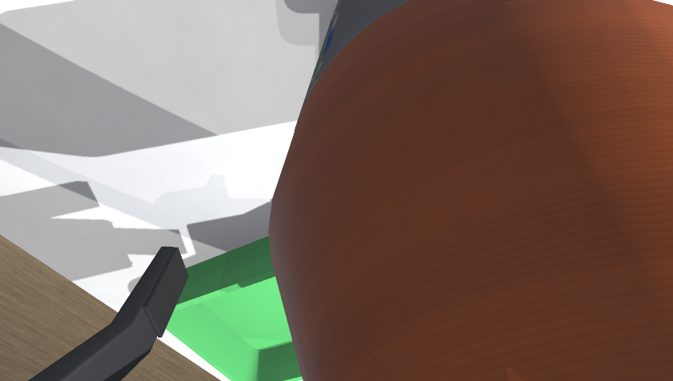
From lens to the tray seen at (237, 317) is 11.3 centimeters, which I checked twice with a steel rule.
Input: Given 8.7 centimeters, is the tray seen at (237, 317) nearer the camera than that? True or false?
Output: False
